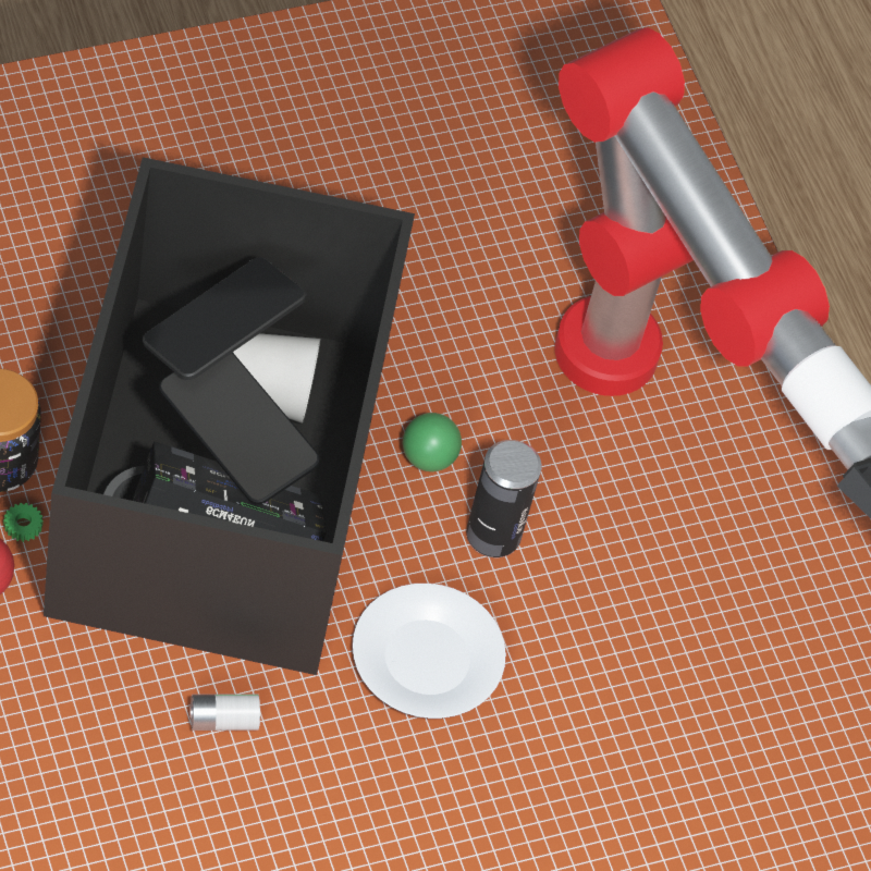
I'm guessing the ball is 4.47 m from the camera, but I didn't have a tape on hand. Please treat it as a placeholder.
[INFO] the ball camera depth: 3.33 m.
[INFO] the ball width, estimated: 0.05 m.
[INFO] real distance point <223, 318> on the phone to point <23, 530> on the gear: 0.28 m.
